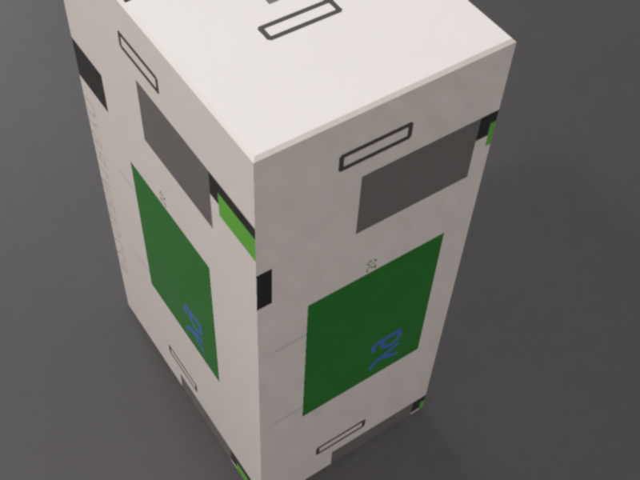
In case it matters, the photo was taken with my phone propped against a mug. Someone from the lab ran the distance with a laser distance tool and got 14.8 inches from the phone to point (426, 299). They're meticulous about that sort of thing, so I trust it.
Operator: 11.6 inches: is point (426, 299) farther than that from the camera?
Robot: yes
